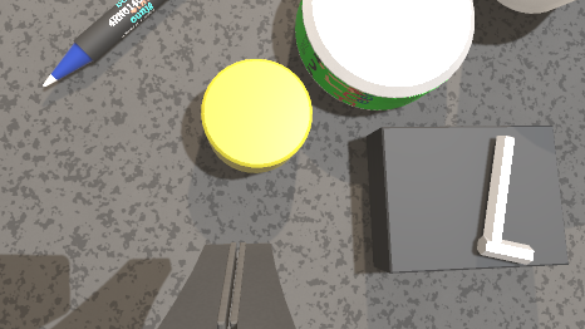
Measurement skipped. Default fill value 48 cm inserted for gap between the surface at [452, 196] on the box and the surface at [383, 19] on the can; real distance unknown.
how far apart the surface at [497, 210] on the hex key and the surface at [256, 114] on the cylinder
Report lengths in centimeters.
11.7 cm
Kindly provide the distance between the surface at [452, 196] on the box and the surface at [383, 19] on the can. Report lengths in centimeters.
8.8 cm
